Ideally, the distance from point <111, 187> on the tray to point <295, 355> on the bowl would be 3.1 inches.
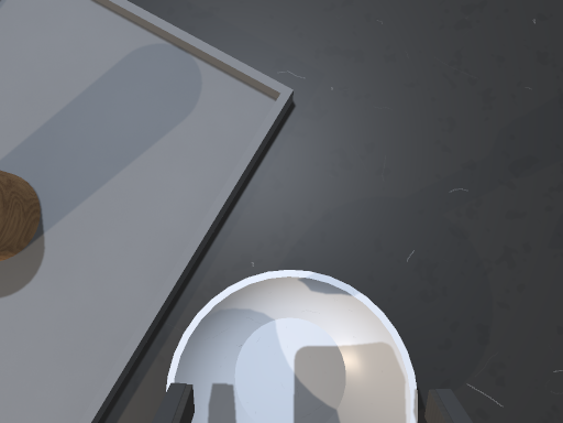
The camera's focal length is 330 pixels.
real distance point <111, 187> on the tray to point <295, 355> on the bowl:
5.2 inches.
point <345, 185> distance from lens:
7.2 inches.
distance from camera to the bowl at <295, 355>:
6.6 inches.
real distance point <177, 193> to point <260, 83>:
3 inches.
